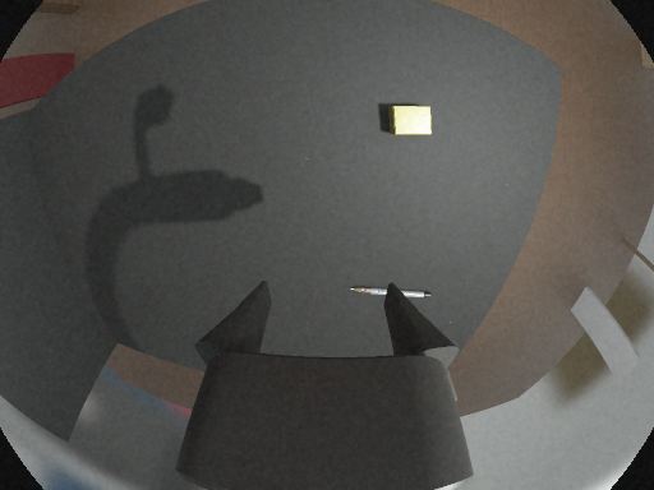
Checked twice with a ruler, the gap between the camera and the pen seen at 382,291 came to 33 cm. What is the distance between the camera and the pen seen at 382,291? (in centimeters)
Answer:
33
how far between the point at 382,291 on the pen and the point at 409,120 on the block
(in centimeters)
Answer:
23.2
